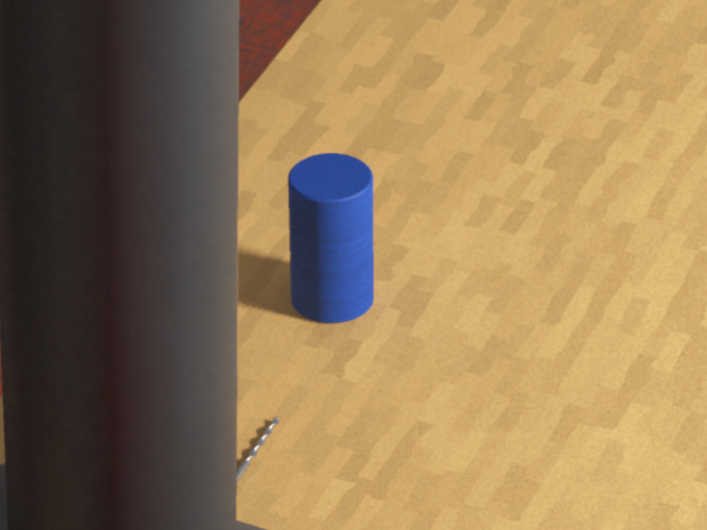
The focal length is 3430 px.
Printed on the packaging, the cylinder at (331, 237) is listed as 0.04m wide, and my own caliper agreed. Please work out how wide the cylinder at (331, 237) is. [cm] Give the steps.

True size ≈ 4.0 cm (your figure)
There's nothing to calculate: the width is 4.0 cm.
